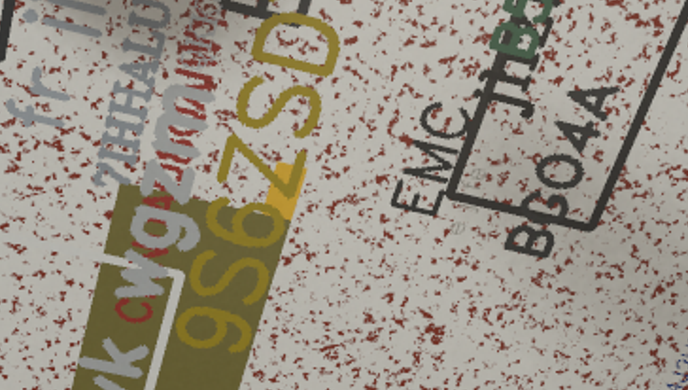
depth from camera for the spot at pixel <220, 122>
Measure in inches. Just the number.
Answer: 12
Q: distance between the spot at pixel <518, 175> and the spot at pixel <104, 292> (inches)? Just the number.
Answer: 5
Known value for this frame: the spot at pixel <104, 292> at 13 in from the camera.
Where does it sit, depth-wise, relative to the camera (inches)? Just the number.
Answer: 13
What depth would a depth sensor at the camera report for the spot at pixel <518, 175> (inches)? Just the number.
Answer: 12
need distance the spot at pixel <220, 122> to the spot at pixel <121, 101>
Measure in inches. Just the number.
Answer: 1
